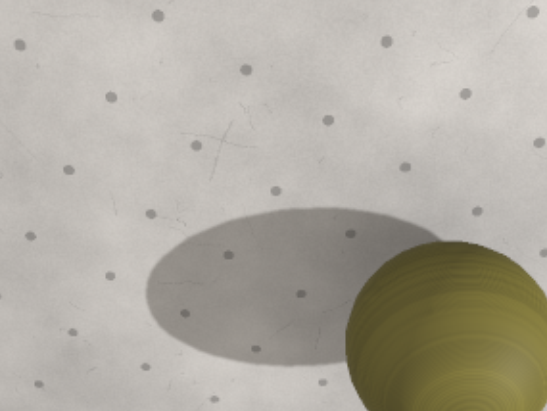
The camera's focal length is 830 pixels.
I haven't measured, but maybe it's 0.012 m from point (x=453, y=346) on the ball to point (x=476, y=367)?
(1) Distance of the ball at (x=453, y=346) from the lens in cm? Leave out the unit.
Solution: 23
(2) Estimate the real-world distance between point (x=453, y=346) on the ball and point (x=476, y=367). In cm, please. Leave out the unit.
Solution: 0.9
